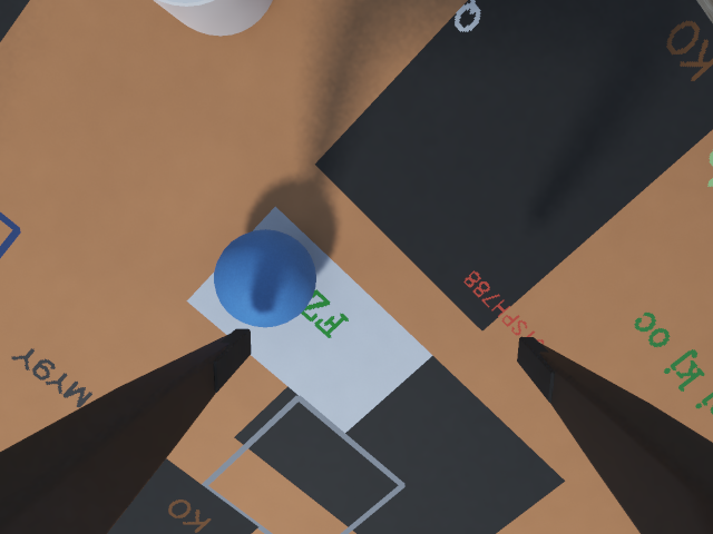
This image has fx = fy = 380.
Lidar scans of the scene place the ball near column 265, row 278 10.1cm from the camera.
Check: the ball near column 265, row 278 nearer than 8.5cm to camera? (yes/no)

no

